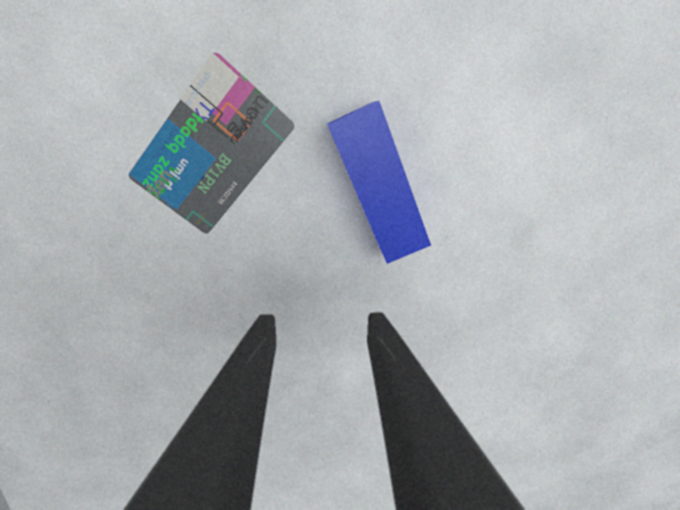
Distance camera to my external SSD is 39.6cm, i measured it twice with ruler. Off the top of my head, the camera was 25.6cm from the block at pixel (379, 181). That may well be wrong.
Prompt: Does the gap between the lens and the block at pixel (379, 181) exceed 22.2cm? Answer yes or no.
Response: No.

